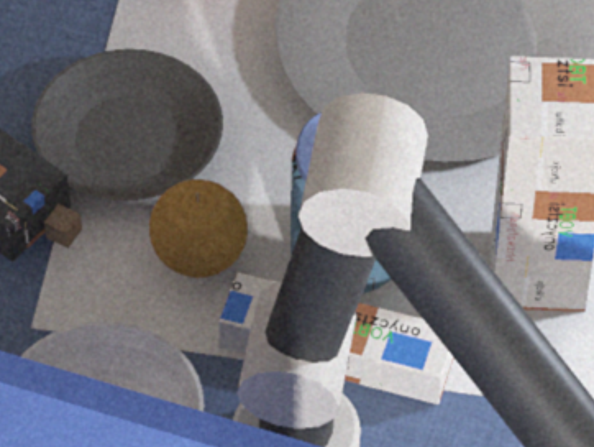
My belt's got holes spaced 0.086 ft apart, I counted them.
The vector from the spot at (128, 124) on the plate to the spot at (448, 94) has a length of 0.8 ft.
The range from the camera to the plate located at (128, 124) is 7.8 ft.
